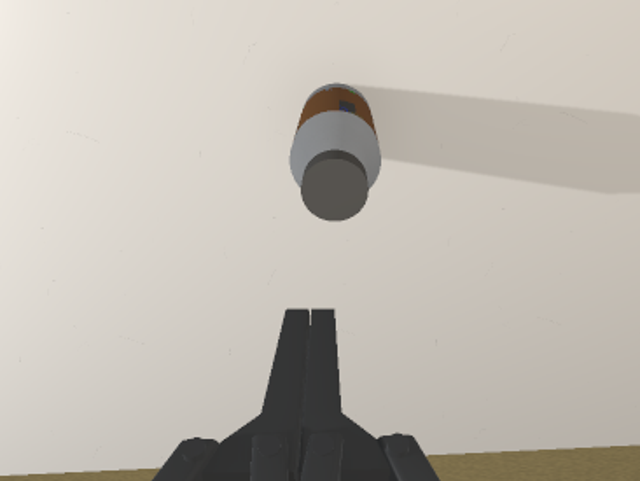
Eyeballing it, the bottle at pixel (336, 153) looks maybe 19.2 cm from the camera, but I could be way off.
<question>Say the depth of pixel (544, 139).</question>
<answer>approx. 34.4 cm</answer>
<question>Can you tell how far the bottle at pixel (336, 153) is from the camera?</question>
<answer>approx. 22.7 cm</answer>
